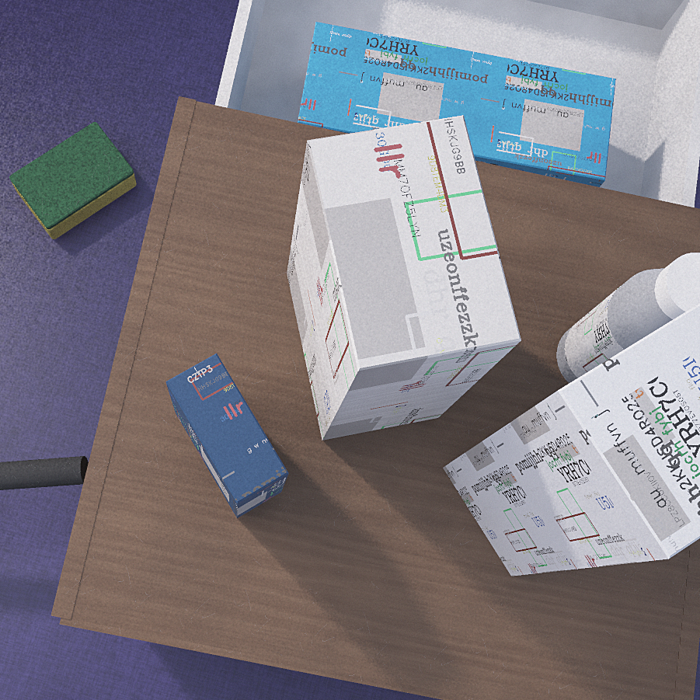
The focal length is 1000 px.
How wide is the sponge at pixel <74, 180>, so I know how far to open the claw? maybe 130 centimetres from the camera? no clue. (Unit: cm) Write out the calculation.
Distance ≈ 94.0 cm
Endpoints: (53, 148), (95, 211)
Span in pixels = √((95 − 53)² + (211 − 148)²) = 76 px
True span = distance × span in pixels / focal length = 94.0 × 76 / 1000 = 7.1 cm
